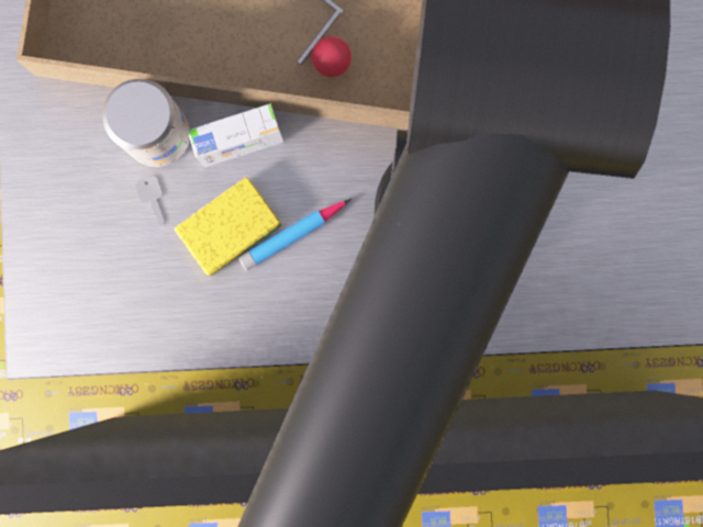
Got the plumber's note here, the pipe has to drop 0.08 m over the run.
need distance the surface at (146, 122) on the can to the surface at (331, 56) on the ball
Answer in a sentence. The surface at (146, 122) on the can and the surface at (331, 56) on the ball are 0.2 m apart.
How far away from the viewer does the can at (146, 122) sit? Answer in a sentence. Along the camera's viewing axis, the can at (146, 122) is 1.217 m out.
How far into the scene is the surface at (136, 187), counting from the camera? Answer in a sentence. Measured from the camera, the surface at (136, 187) is 1.332 m away.
